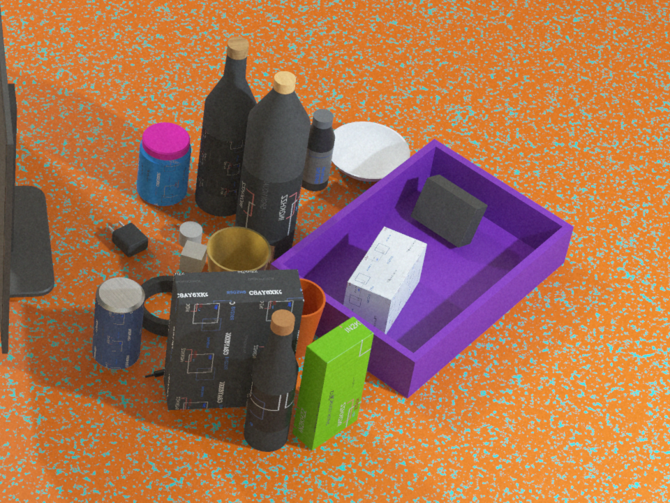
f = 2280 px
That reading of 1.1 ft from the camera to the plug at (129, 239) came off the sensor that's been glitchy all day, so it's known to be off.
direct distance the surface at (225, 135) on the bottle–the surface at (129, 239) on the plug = 0.7 ft
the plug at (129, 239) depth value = 10.8 ft
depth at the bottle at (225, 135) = 10.7 ft
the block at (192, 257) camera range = 10.7 ft
